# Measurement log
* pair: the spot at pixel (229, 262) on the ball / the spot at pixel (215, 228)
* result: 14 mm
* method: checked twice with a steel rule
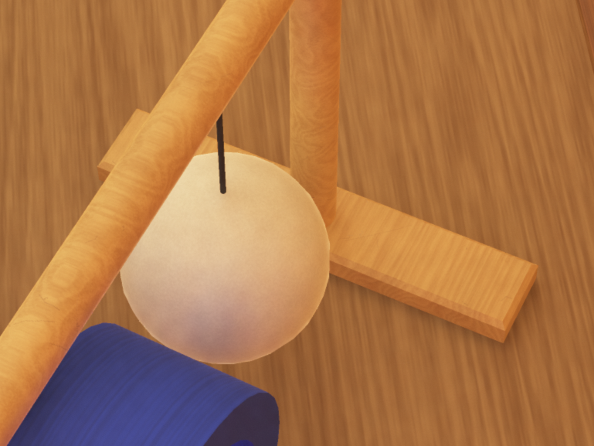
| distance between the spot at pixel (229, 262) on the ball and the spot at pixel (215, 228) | 14 mm |
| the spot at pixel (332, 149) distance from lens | 841 mm |
